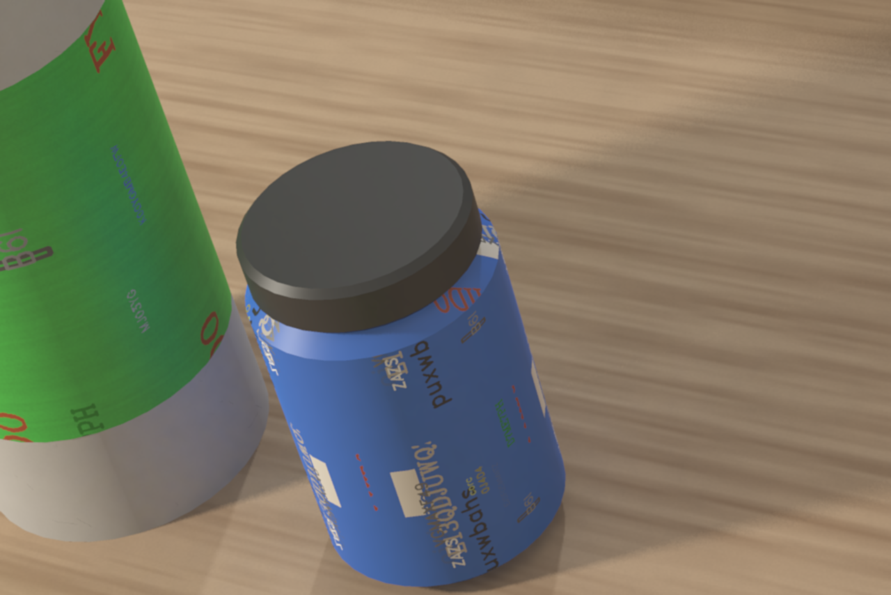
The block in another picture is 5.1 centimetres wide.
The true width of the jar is 6.7 centimetres.
